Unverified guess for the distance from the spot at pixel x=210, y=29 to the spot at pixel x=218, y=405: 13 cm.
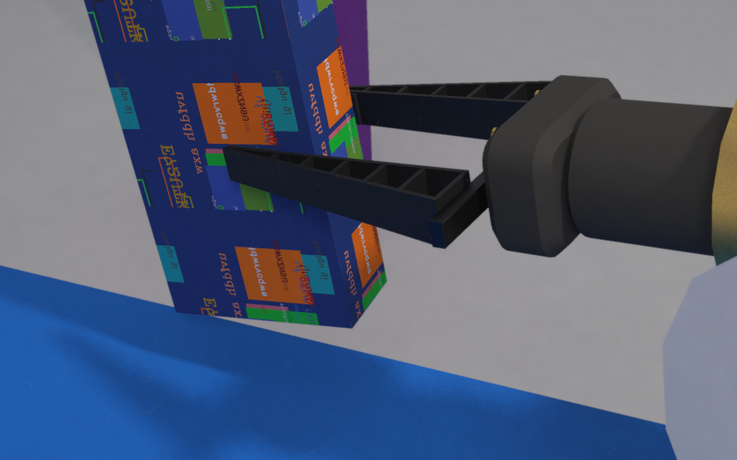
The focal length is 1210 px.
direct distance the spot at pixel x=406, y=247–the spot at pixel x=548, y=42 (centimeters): 79.6
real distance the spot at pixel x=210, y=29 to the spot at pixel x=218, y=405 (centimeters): 18.4
